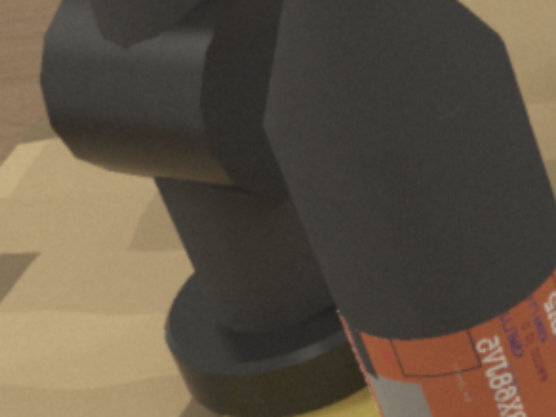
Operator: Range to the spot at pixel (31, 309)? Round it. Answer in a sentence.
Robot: The range from the camera to the spot at pixel (31, 309) is 1.18 metres.
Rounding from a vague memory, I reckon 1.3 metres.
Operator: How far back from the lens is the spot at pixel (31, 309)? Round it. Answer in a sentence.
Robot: The distance between the lens and the spot at pixel (31, 309) is 1.18 metres.
